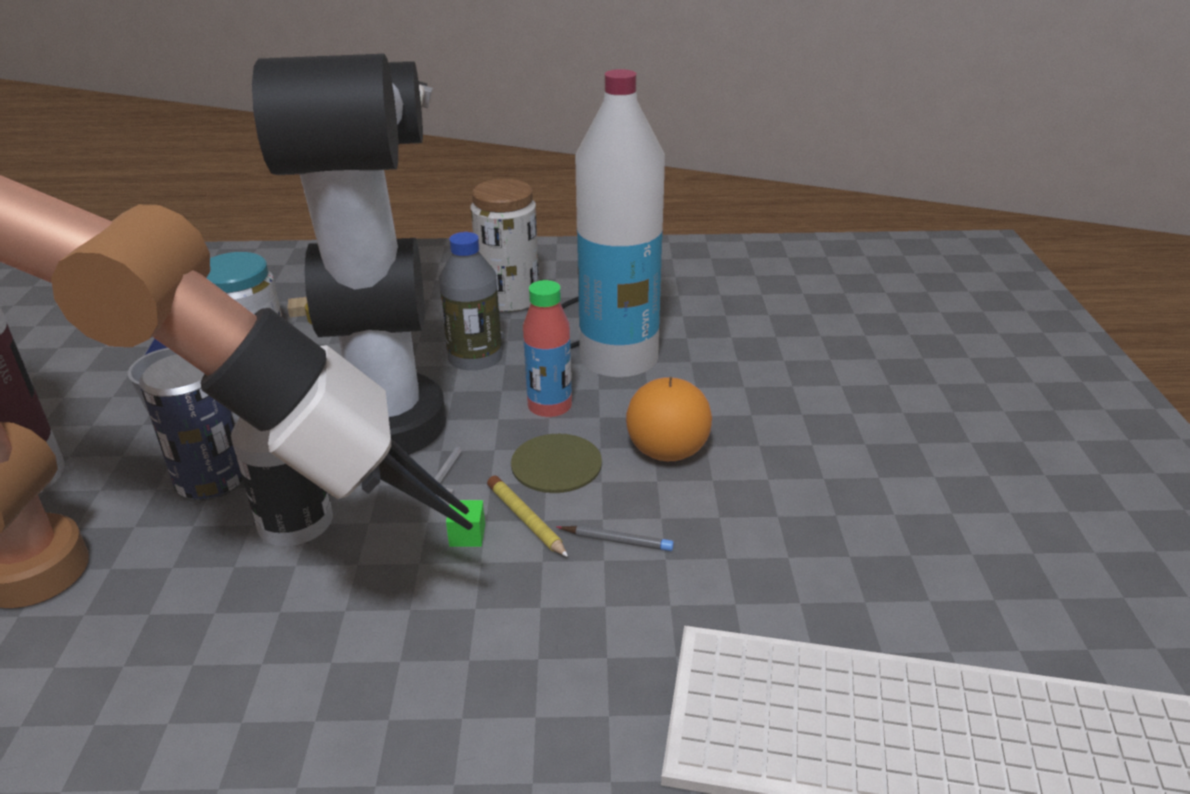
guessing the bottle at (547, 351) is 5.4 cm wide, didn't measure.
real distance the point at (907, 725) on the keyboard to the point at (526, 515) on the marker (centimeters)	34.9
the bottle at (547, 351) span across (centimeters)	4.5
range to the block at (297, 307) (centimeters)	113.9
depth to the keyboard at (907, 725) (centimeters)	64.2
